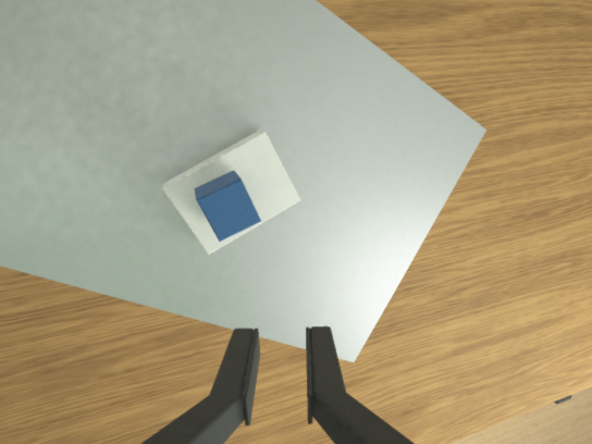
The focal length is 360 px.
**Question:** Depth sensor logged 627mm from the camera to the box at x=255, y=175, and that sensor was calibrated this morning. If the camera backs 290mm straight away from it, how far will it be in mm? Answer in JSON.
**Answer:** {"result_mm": 917}

